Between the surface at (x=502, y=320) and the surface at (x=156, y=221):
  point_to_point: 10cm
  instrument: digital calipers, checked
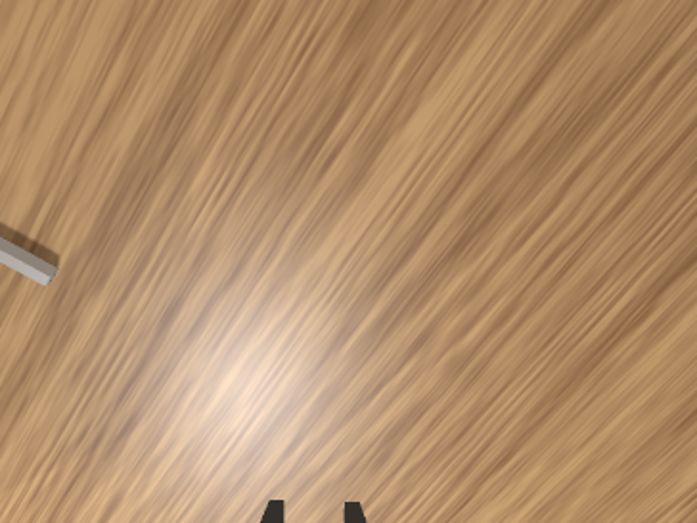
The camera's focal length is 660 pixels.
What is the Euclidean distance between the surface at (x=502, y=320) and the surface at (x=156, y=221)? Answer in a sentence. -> You said it's 10cm.
